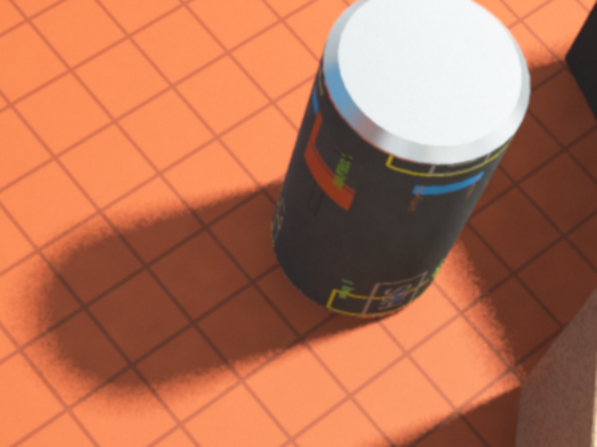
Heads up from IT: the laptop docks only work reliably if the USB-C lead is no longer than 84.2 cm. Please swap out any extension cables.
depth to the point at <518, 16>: 64.1 cm
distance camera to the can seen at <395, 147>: 45.9 cm
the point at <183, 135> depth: 58.9 cm
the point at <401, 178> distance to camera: 47 cm
